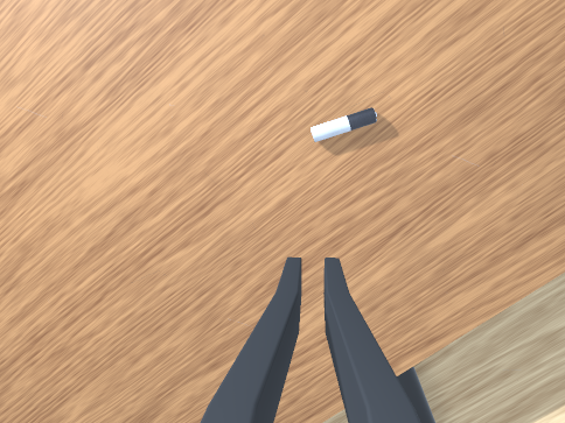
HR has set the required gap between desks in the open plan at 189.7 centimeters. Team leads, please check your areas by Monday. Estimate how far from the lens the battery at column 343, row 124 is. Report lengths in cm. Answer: 20.8
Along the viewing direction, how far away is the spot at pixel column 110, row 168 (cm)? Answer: 24.4
